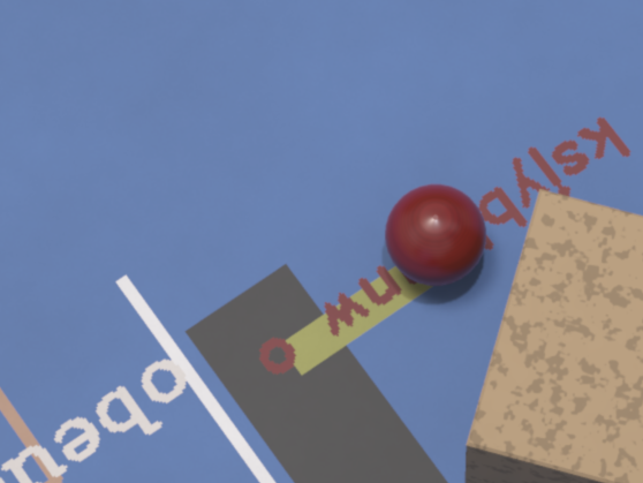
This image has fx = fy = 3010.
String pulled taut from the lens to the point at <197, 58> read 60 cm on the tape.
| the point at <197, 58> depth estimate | 60 cm |
